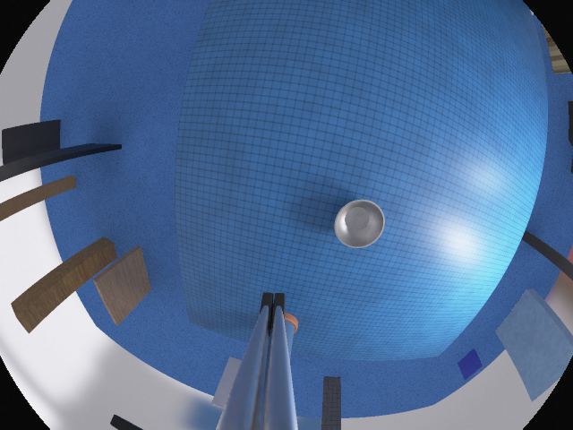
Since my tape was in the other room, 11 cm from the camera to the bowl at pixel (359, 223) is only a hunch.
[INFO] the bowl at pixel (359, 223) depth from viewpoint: 37.7 cm.
